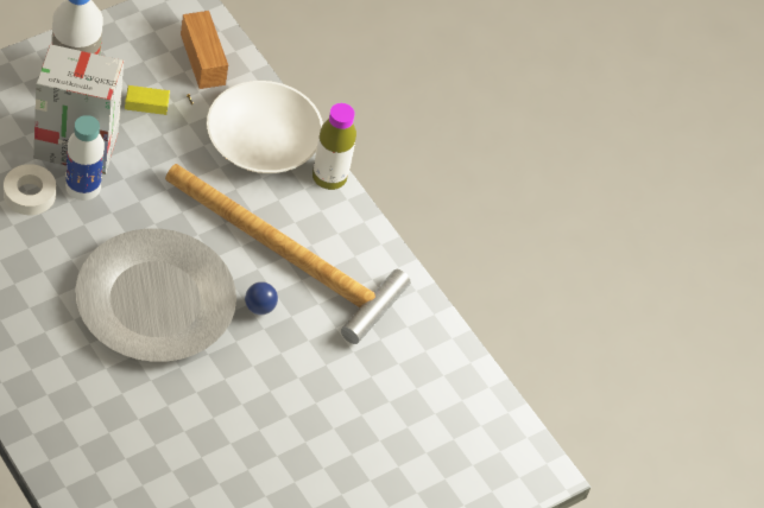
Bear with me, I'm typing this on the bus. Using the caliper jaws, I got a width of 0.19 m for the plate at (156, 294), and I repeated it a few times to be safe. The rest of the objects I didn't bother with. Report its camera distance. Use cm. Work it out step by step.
Actual size = 19.0 cm (from the question)
Edges: (76, 294), (235, 294)
Size in the image = 235 - 76 = 159 px
Focal length ≈ 2330 px
Depth = focal length · actual size / size in the image = 2330 · 19.0 / 159 = 278.4 cm
